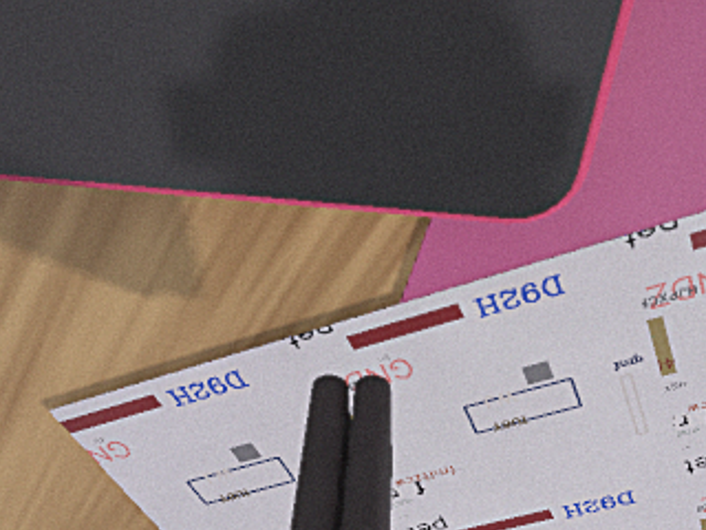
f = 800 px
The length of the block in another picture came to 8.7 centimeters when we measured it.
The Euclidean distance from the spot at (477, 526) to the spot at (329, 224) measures 8.8 centimeters.
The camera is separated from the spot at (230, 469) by 17.4 centimeters.
